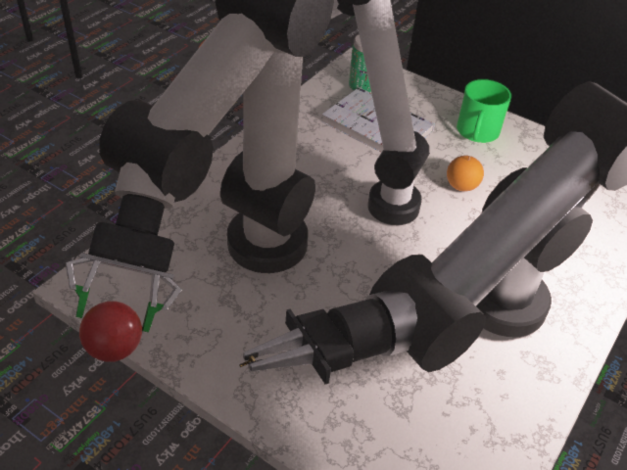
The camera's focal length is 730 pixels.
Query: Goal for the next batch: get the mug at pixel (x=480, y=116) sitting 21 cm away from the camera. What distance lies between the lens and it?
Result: 139 cm.
